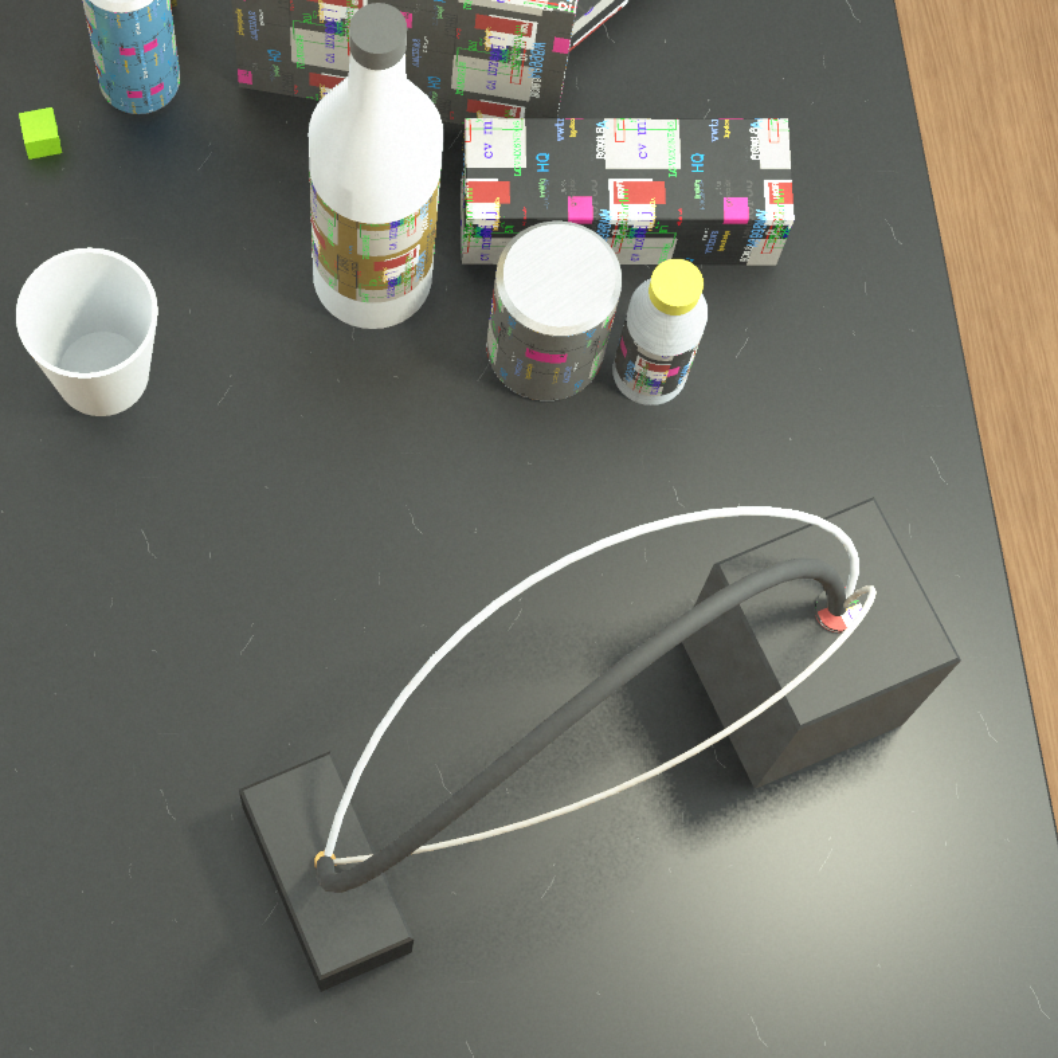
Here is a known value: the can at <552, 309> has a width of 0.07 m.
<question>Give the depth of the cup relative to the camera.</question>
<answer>1.47 m</answer>
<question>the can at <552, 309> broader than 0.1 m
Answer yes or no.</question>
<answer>No</answer>
